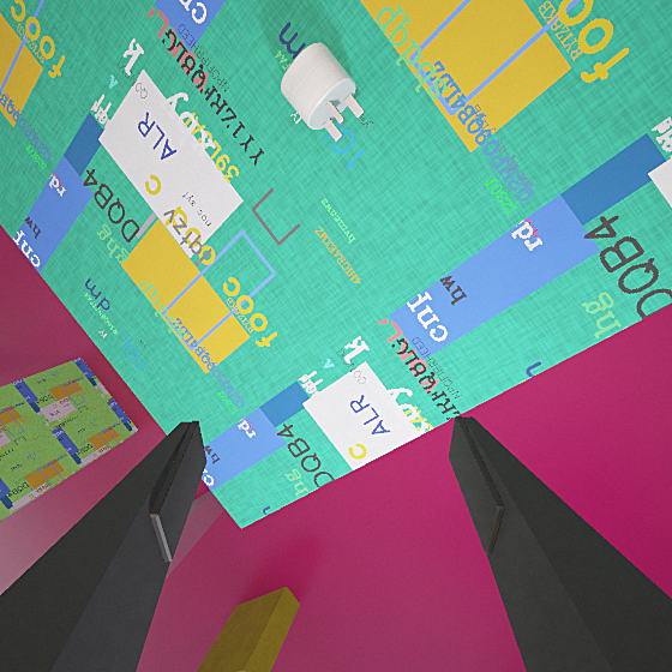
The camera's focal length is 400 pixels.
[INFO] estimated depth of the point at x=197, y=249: 15 inches
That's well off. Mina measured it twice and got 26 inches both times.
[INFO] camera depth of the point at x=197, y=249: 26 inches
